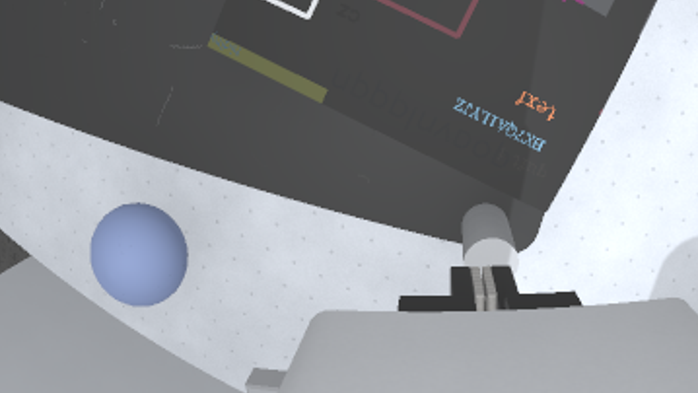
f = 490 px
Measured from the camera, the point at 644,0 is 0.122 meters away.
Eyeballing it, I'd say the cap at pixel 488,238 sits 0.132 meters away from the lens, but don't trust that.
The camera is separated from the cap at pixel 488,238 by 0.136 meters.
